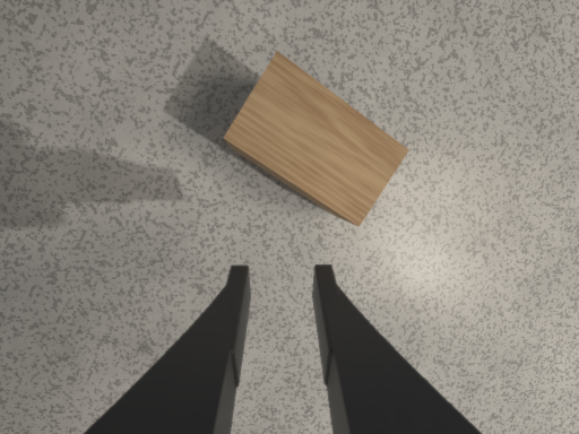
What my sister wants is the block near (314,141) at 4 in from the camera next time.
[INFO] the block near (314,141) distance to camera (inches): 5
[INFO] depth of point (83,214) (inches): 6
